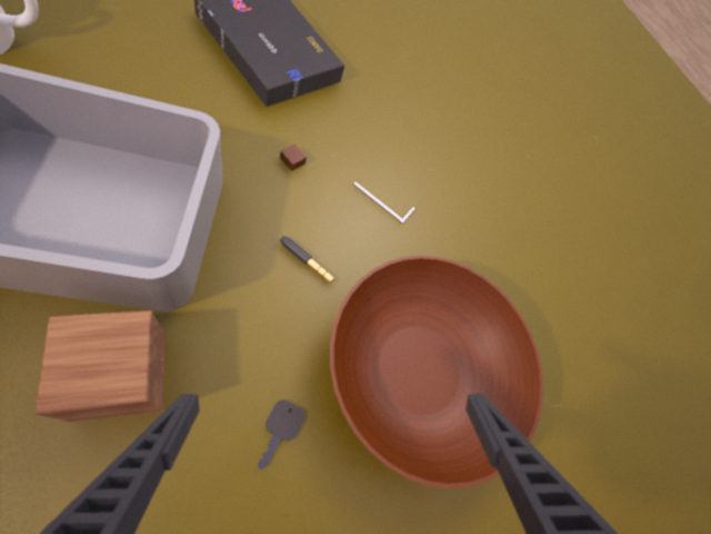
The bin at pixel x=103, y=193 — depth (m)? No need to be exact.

0.37 m from the camera.

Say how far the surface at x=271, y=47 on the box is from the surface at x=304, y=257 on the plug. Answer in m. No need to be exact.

The distance is about 0.26 m.

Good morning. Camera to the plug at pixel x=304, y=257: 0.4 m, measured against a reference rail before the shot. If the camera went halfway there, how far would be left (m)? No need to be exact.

That comes to 0.2 m.

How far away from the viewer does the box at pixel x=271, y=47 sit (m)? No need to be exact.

0.48 m.

